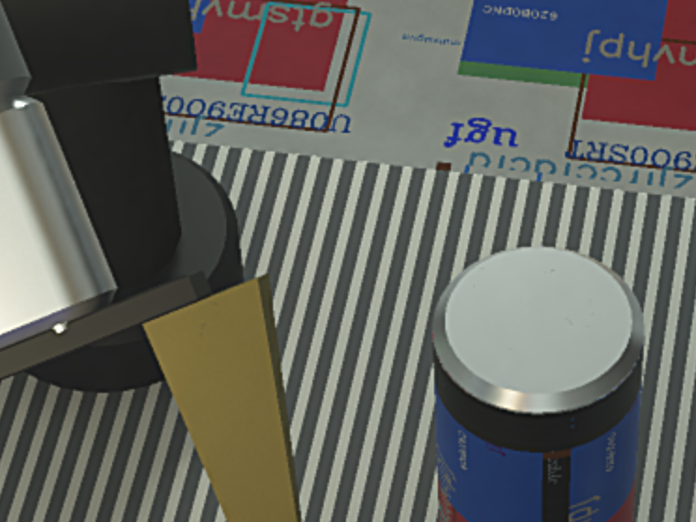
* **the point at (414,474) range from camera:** 96 cm.
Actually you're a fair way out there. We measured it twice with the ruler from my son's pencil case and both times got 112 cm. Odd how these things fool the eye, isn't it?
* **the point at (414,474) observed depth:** 112 cm.
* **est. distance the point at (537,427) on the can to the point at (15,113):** 38 cm.
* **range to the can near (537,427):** 97 cm.
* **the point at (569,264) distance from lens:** 100 cm.
